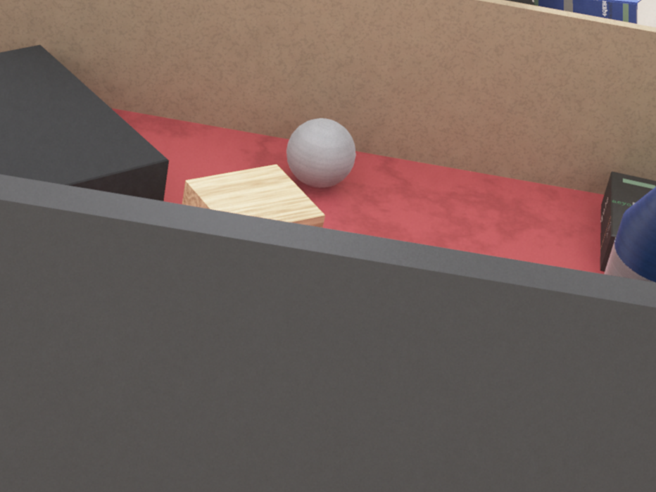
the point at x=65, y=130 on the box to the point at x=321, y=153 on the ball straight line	155 millimeters
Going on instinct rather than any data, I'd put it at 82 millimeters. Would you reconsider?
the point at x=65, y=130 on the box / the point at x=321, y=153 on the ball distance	155 millimeters
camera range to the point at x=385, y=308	764 millimeters
